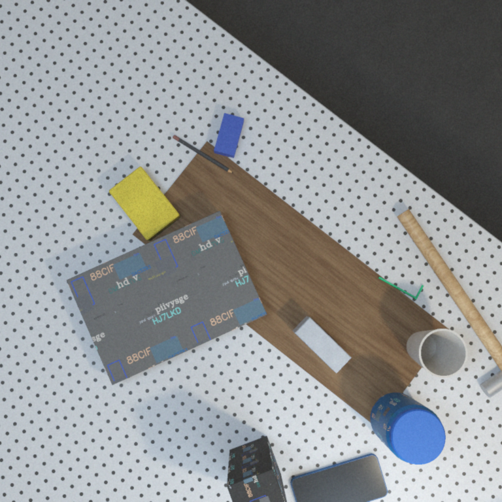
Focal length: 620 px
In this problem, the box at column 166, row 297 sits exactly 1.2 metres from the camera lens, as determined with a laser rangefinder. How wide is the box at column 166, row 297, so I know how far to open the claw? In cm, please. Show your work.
Distance ~ 120.0 cm (from the question)
Edges: (142, 246), (189, 349)
Span in pixels = sqrt((189 - 142)**2 + (349 - 246)**2) = 113 px
Physical span = distance * span in pixels / focal length = 120.0 * 113 / 620 = 21.9 cm
